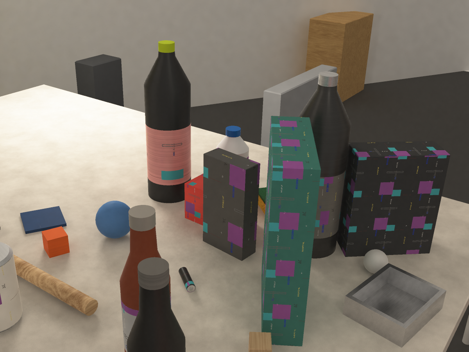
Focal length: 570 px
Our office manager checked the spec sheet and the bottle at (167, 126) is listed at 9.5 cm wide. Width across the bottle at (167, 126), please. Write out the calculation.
True size = 9.5 cm (as stated)
No estimate is needed, so the answer is 9.5 cm.
